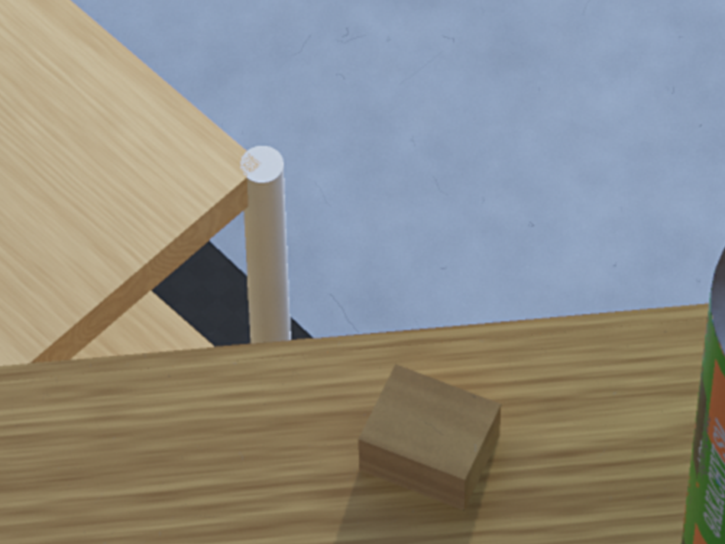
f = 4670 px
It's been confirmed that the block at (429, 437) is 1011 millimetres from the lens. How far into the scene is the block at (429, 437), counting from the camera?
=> 1011 millimetres
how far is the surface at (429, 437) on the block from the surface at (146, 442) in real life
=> 64 millimetres
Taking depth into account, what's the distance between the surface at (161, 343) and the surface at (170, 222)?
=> 156 millimetres
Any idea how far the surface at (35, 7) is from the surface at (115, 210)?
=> 77 millimetres
